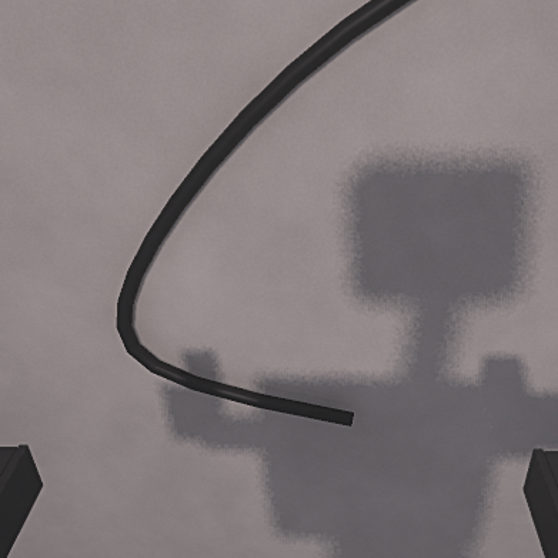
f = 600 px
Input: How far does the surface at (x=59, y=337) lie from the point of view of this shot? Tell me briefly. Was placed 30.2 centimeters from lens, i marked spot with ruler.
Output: Seen from the camera, the surface at (x=59, y=337) lies at a depth of 30.2 centimeters.
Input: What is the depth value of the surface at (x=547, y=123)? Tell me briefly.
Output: The surface at (x=547, y=123) sits 21.3 centimeters from the camera.
